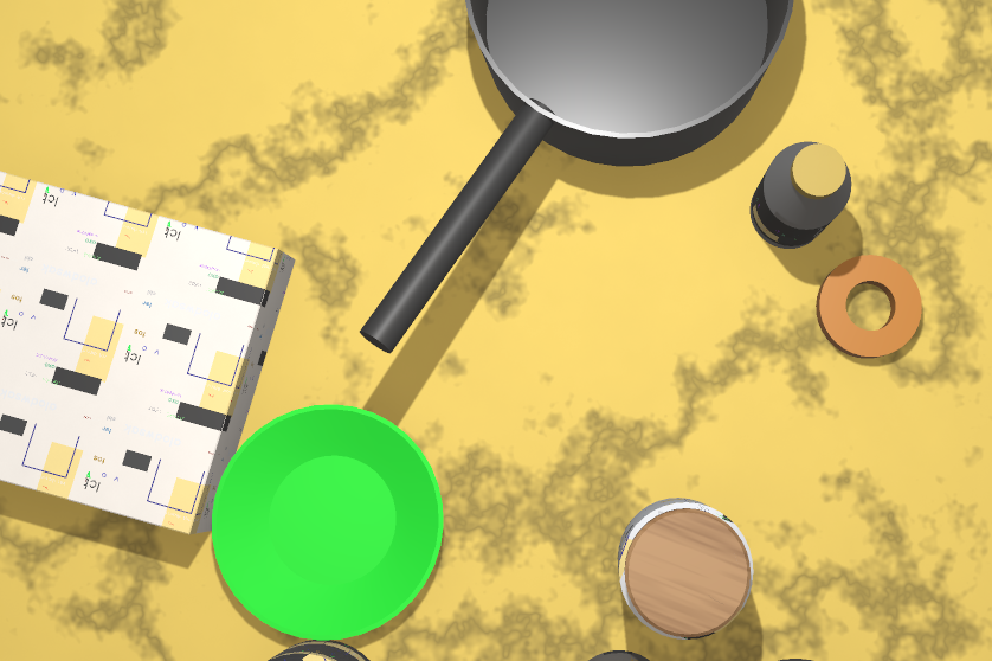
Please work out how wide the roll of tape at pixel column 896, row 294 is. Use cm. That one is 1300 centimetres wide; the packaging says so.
That 1300 centimetres doesn't fit this picture. I'd estimate 6.7 centimetres.
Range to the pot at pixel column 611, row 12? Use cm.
110.5 centimetres.
